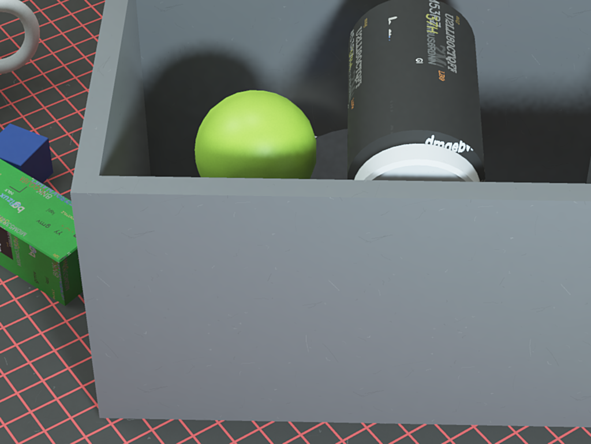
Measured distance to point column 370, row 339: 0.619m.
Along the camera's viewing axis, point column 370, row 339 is 0.619m out.
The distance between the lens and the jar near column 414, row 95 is 0.599m.
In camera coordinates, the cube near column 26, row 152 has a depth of 0.738m.
